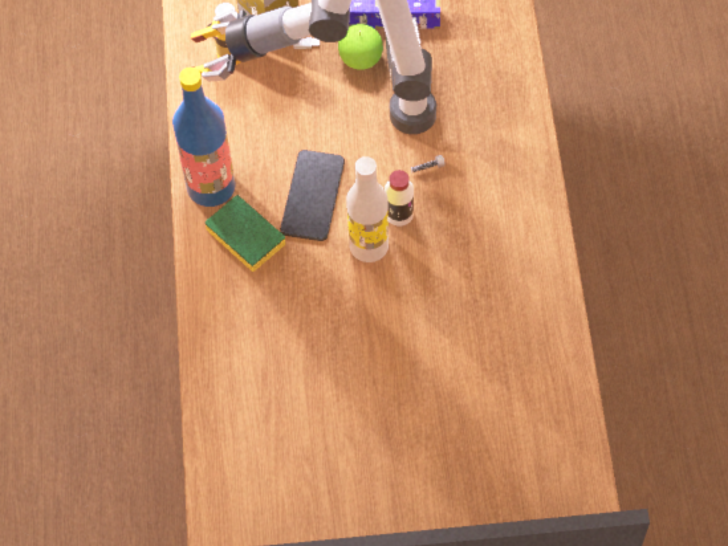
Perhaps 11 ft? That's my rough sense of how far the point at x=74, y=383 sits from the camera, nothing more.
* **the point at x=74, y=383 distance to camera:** 11.6 ft
